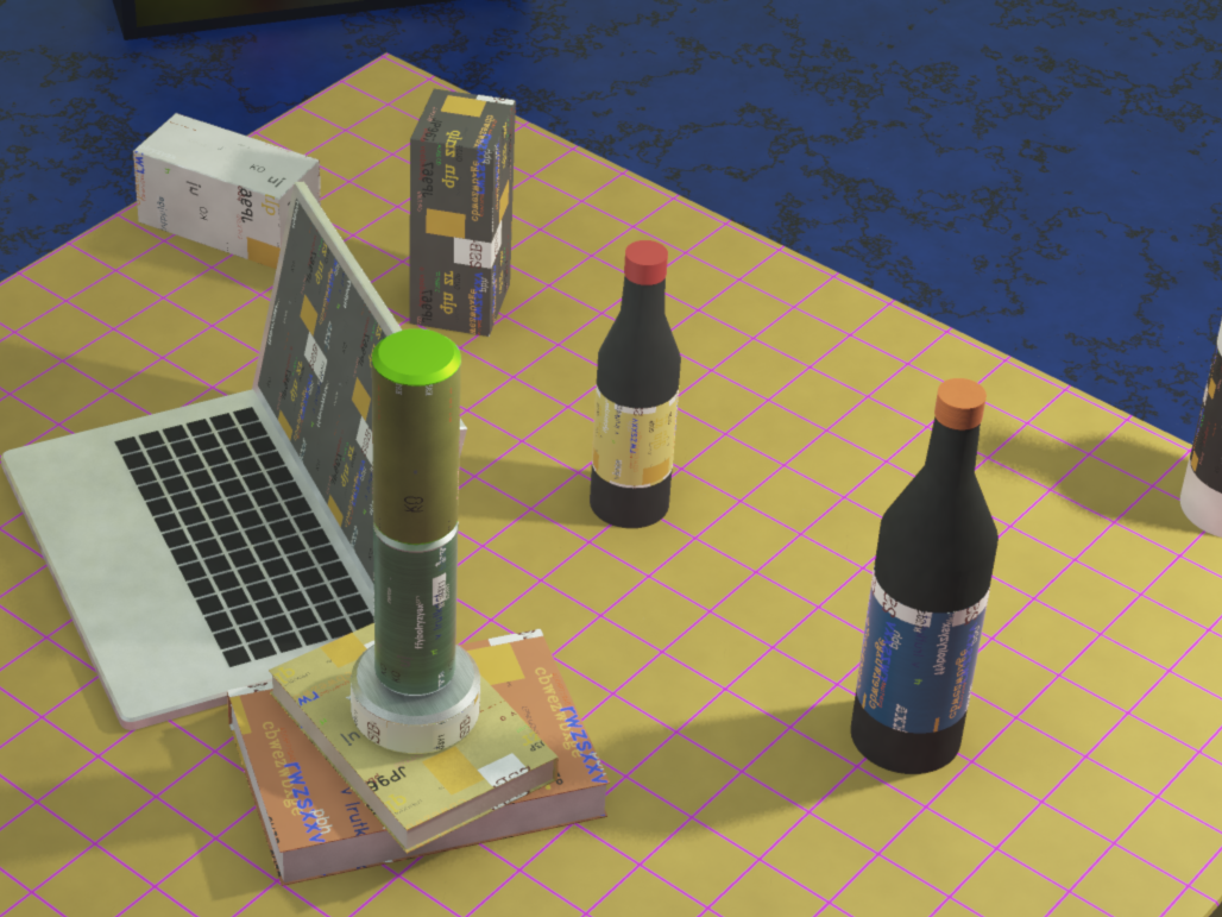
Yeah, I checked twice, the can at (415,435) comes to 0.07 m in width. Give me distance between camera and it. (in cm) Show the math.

True span: about 7.0 cm (as stated)
Opposite edges: (372, 436), (459, 436)
Apparent span = 459 - 372 = 87 px
Focal length: about 2830 px
Depth = focal length * true span / apparent span = 2830 * 7.0 / 87 = 227.7 cm
